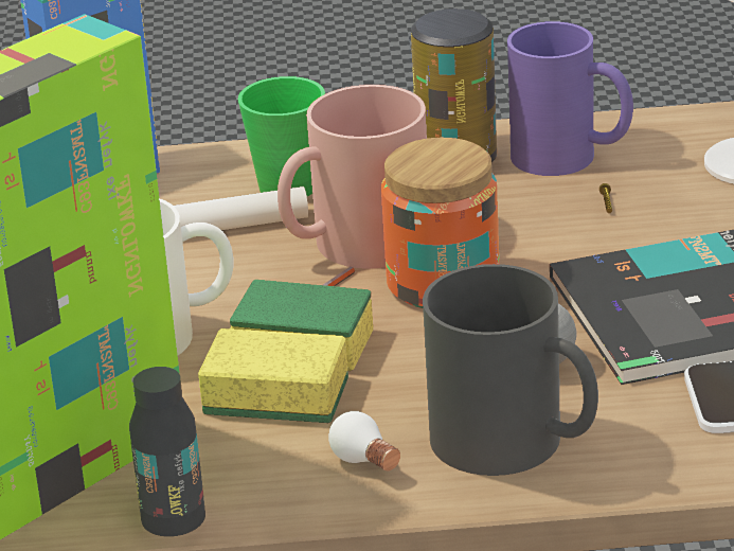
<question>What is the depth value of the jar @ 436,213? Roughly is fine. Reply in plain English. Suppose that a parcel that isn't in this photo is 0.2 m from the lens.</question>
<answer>The distance between the lens and the jar @ 436,213 is 1.7 m.</answer>
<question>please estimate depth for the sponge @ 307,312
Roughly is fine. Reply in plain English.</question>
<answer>The range from the camera to the sponge @ 307,312 is 1.7 m.</answer>
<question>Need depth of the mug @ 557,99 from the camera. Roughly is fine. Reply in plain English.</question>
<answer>The distance from the camera to the mug @ 557,99 is 1.9 m.</answer>
